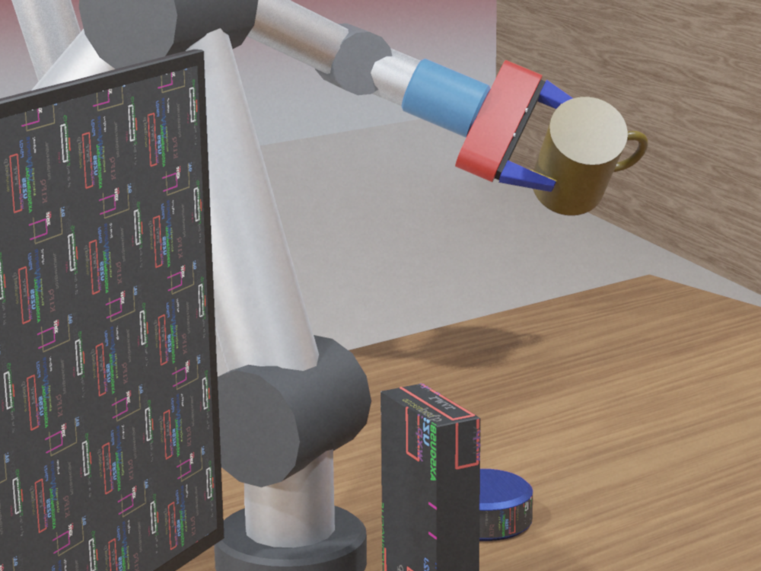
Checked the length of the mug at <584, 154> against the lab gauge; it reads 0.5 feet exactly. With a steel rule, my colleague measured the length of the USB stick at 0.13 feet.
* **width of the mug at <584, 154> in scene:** 0.3 feet
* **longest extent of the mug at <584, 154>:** 0.5 feet
